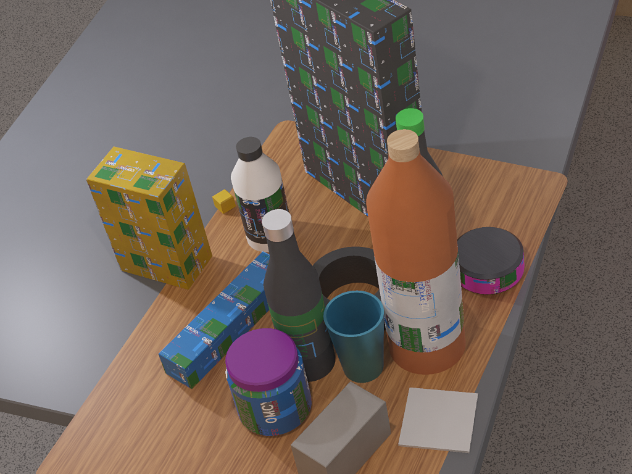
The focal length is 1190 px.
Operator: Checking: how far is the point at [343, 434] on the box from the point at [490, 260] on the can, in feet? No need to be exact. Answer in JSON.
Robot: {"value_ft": 1}
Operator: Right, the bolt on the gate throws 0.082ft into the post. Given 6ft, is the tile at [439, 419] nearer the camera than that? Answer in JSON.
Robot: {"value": true}
